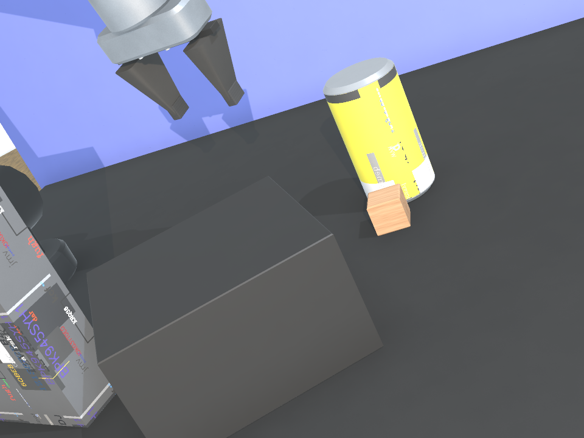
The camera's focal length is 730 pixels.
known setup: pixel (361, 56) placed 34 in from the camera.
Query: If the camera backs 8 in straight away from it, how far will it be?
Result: 42 in
